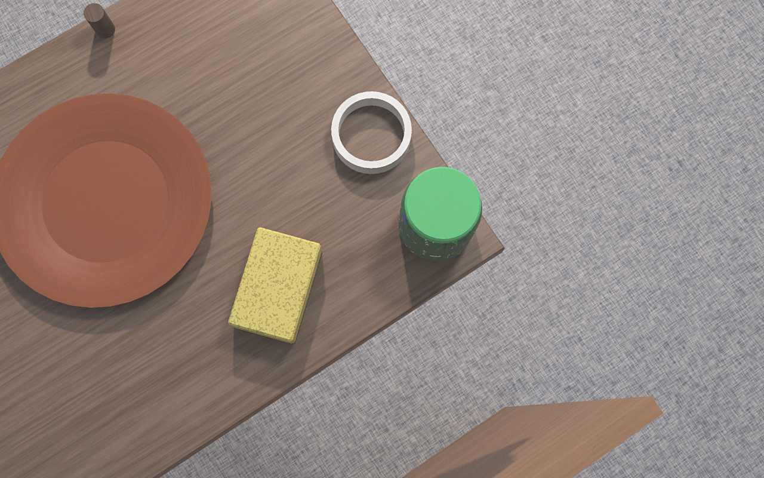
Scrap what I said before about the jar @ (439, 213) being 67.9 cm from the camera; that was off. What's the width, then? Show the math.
Depth ≈ 87.8 cm
Opposite edges: (403, 195), (474, 231)
Apparent span = √((474 - 403)² + (231 - 195)²) = 80 px
Focal length ≈ 850 px
Real span = depth · apparent span / focal length = 87.8 · 80 / 850 = 8.3 cm
